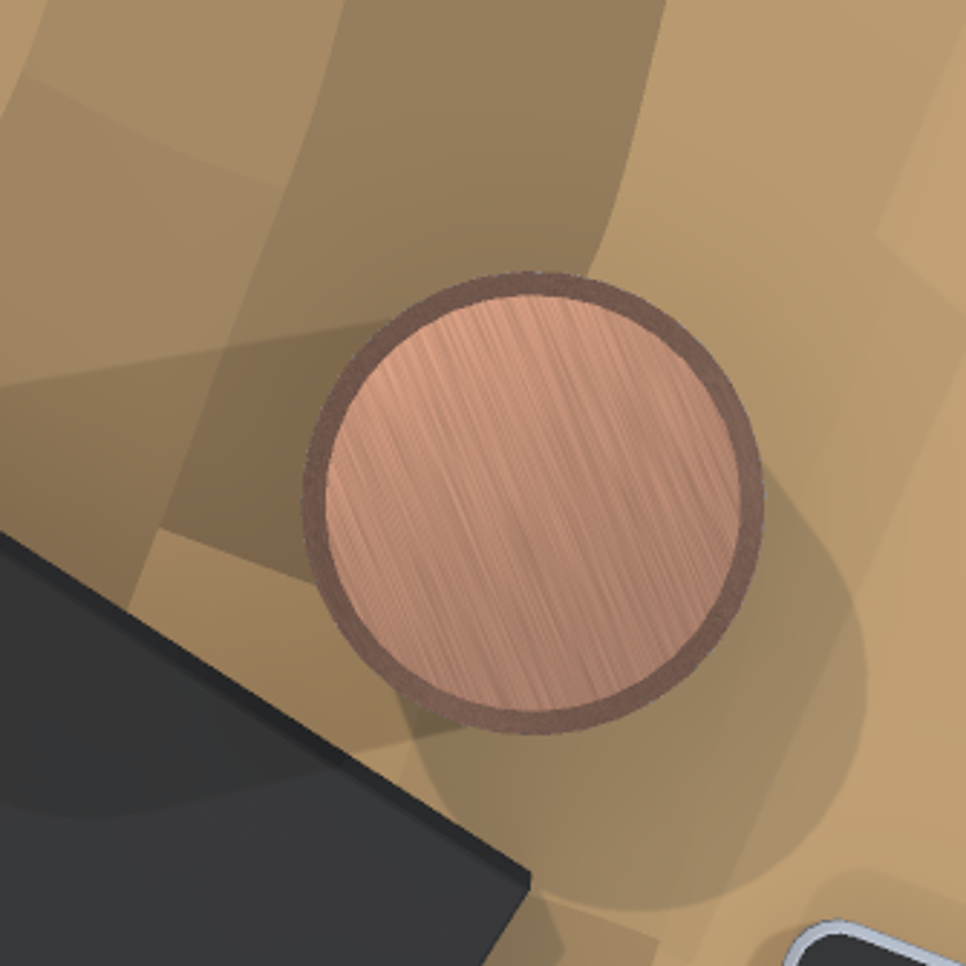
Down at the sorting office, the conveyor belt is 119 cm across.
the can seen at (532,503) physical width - 7 cm.
